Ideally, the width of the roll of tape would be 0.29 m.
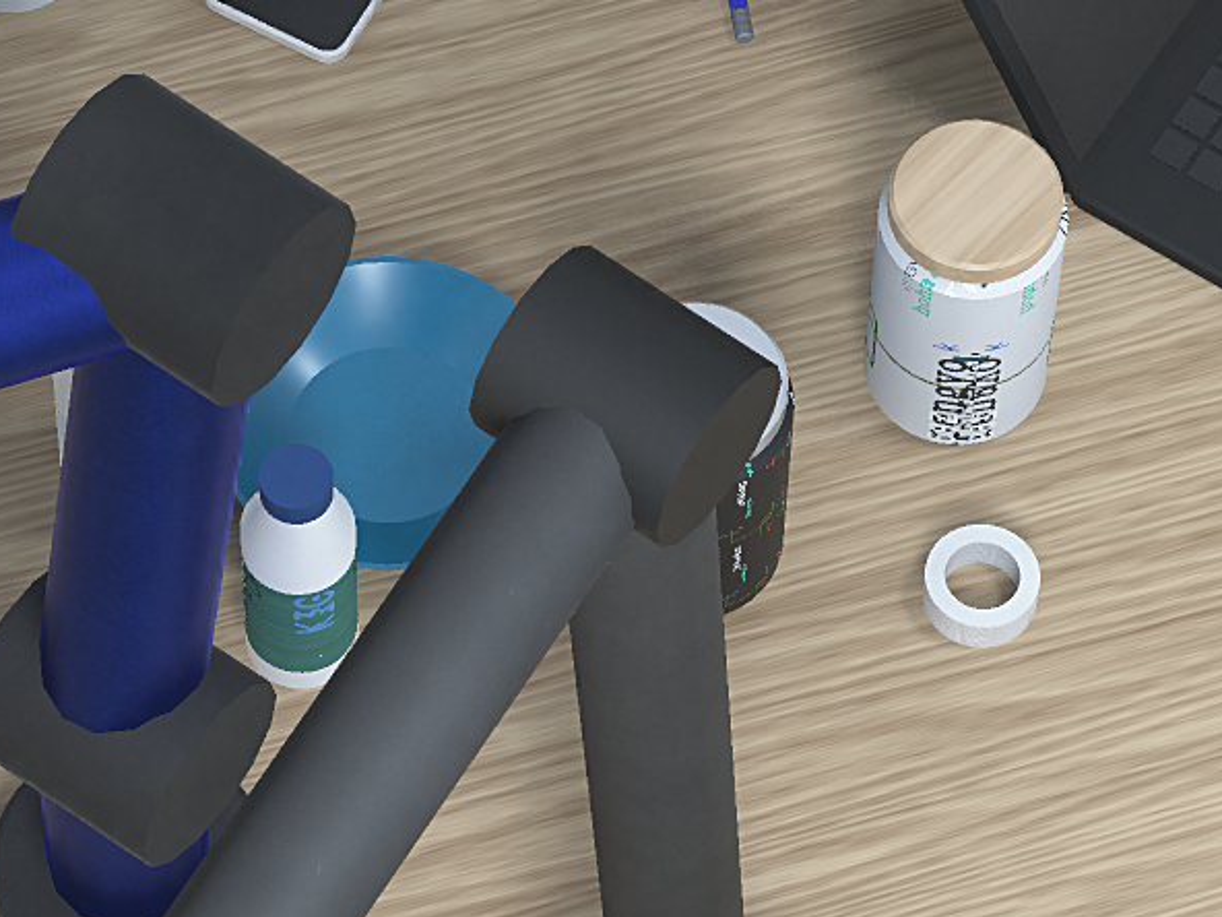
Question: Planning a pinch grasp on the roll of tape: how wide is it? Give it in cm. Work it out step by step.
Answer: Depth ≈ 320.8 cm
Edge pixels: (923, 585), (1039, 585)
Size in the image = 1039 − 923 = 116 px
Focal length ≈ 7670 px
Actual size = depth × size in the image / focal length = 320.8 × 116 / 7670 = 4.9 cm
